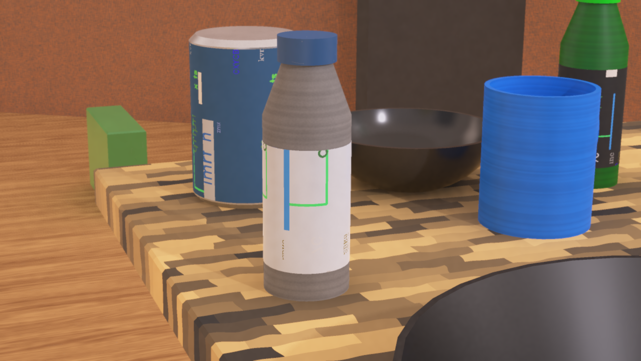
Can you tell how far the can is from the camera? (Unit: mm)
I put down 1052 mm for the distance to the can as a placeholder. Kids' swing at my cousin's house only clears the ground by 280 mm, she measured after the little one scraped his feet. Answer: Measured from the camera, the can is 681 mm away.
